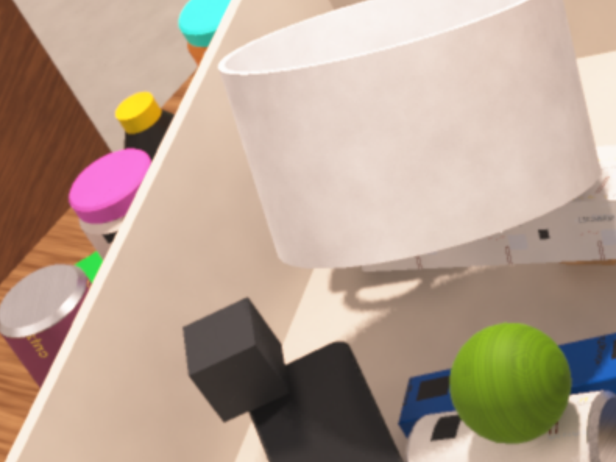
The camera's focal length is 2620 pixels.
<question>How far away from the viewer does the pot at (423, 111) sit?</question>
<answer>141 centimeters</answer>
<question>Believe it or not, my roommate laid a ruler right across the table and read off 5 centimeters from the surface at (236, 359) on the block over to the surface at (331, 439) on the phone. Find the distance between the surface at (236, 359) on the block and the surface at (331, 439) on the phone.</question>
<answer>5 centimeters</answer>
